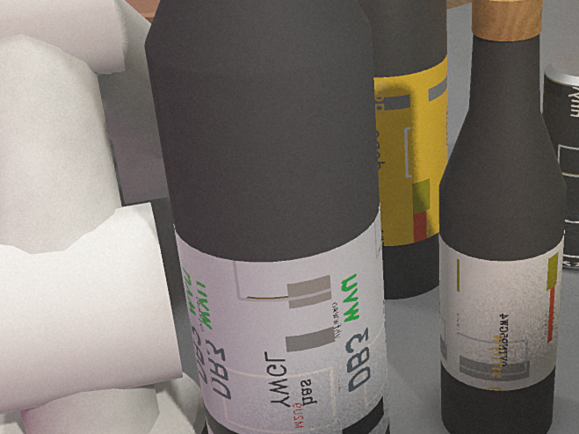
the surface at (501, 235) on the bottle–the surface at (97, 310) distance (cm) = 18
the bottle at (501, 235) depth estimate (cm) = 46
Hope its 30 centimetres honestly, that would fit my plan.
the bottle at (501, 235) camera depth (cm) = 46
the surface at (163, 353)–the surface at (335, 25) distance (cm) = 17
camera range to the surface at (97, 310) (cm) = 45
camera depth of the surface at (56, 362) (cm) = 45
